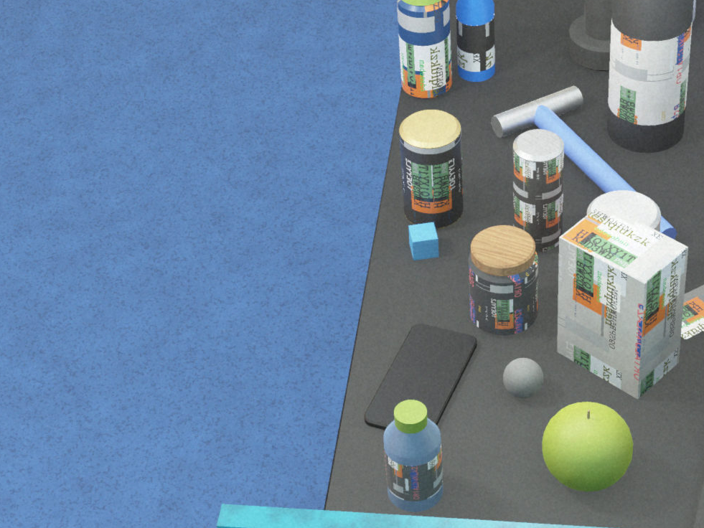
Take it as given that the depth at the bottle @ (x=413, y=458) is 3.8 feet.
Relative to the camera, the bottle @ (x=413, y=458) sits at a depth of 3.8 feet.
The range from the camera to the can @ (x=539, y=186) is 4.4 feet.
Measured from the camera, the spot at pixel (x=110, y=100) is 7.8 feet away.
